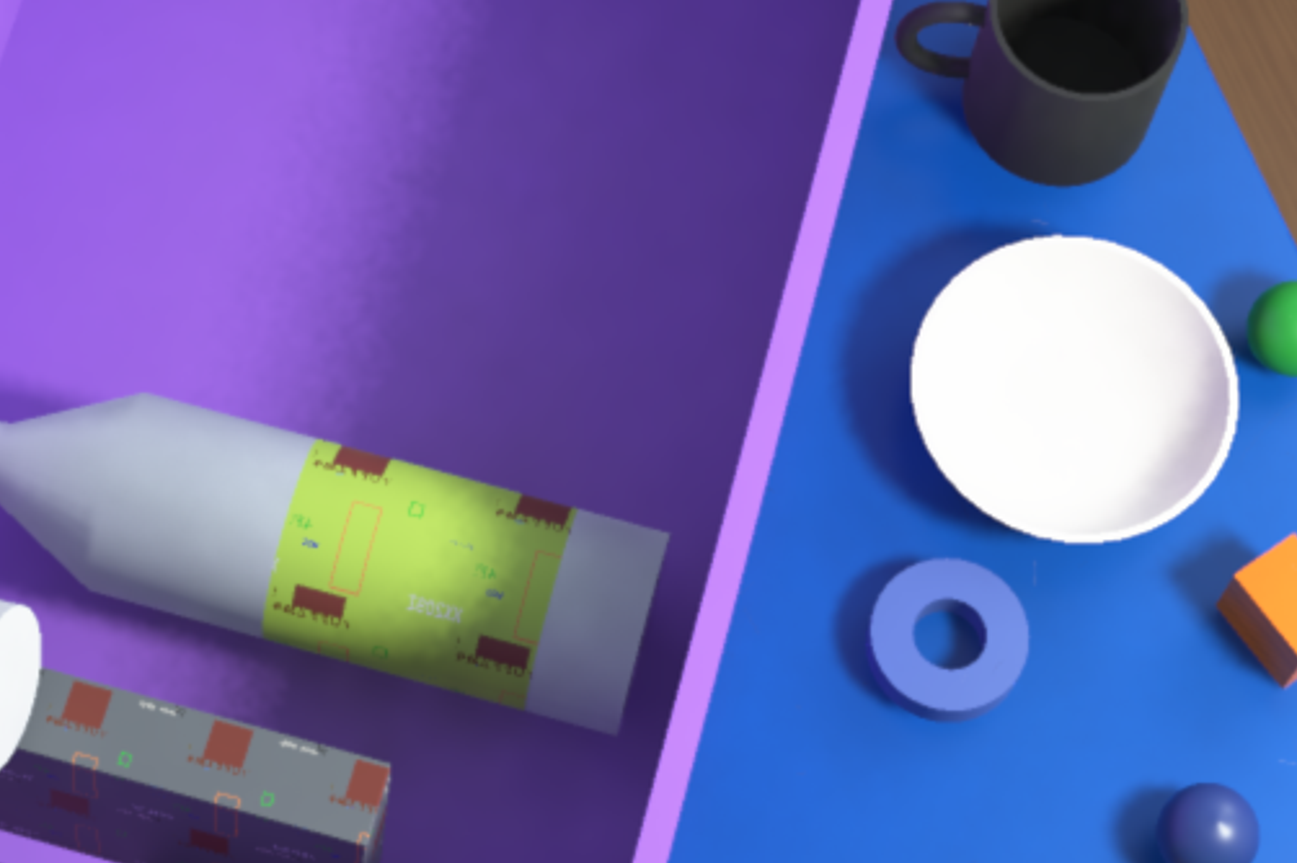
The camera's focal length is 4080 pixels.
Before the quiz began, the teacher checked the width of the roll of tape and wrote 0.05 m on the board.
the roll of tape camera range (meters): 1.32
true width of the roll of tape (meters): 0.05
